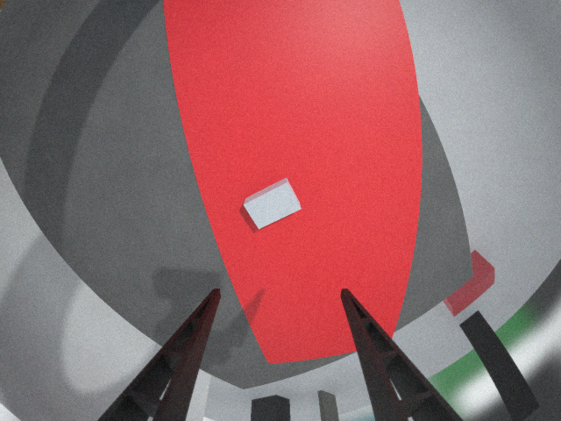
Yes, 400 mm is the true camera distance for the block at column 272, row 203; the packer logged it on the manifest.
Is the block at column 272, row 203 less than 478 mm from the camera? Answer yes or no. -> Yes.
